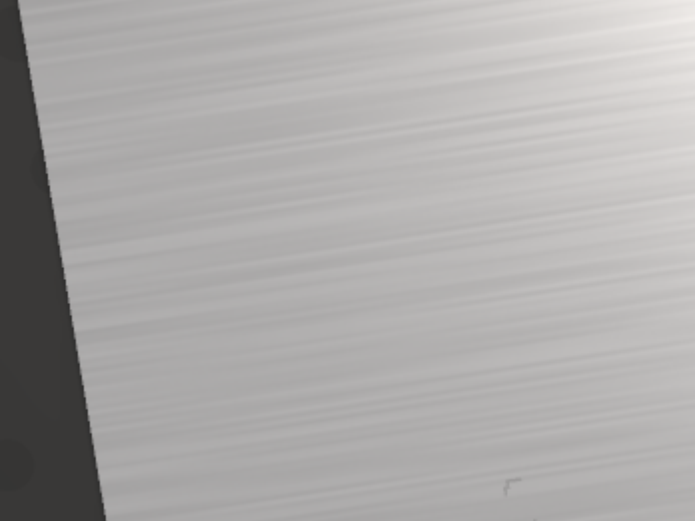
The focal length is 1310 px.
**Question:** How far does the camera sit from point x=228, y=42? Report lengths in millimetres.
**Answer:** 154

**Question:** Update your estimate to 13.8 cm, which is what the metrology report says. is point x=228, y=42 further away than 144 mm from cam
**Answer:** No

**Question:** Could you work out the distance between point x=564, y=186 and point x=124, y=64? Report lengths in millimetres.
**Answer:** 49

